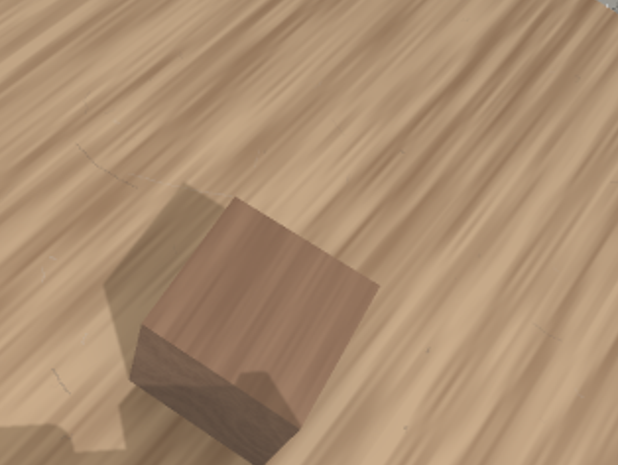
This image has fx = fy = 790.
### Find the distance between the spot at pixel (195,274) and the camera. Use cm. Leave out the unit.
20

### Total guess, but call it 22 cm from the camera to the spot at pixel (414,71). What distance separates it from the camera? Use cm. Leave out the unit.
31.6

